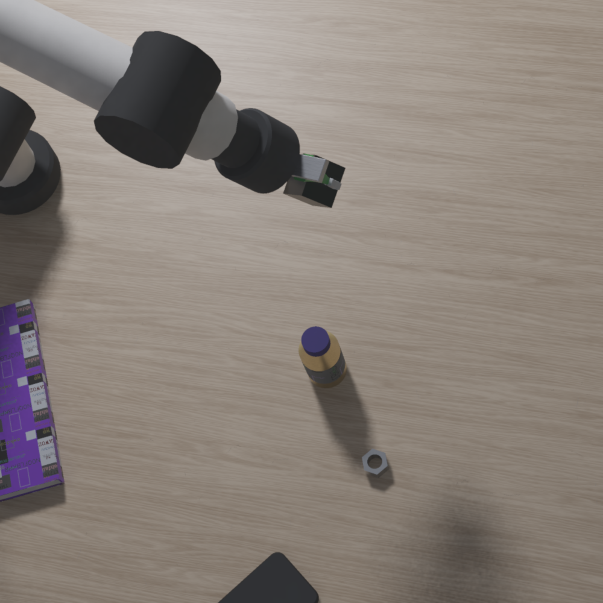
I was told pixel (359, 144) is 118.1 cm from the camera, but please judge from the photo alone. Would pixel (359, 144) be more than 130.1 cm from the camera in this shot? yes
